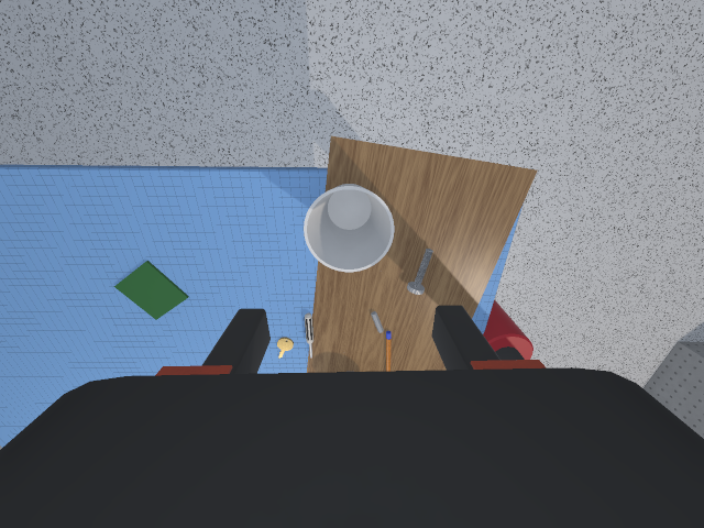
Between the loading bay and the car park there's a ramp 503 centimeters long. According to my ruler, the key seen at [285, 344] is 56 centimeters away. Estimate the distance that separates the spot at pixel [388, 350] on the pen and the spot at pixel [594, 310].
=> 165 centimeters
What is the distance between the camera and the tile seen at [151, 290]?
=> 49.7 centimeters
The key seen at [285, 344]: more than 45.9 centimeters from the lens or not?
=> yep
